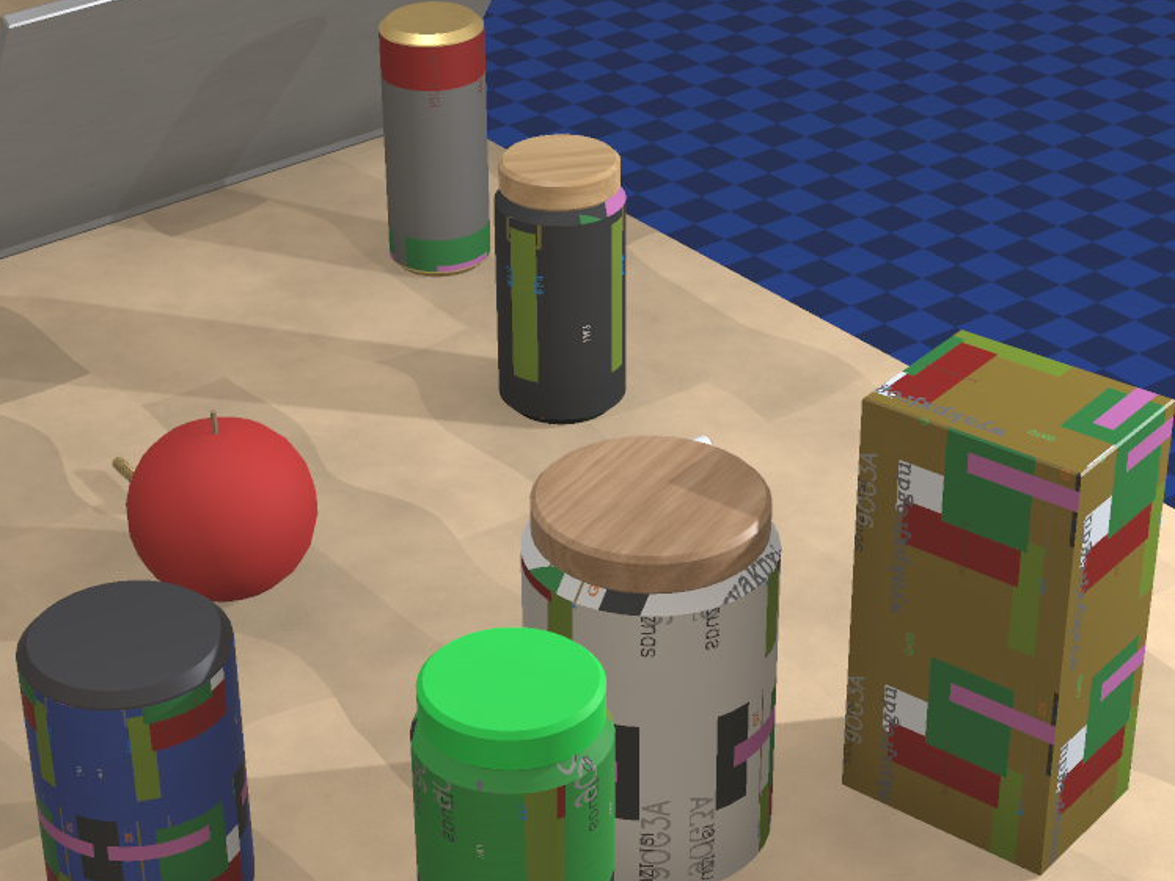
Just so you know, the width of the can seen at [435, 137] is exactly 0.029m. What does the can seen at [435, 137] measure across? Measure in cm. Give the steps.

Actual span = 2.9 cm (from the question)
Answer: 2.9 cm
